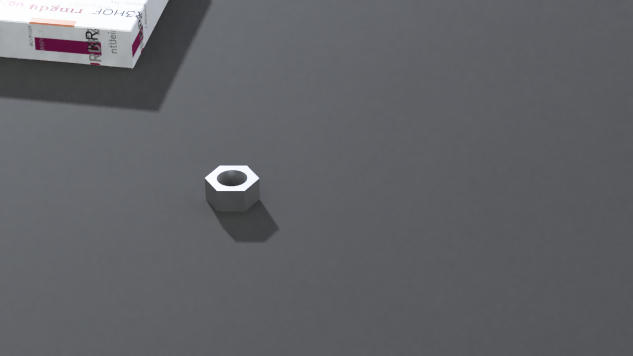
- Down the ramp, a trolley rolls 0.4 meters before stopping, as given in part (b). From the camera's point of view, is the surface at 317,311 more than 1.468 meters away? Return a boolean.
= false
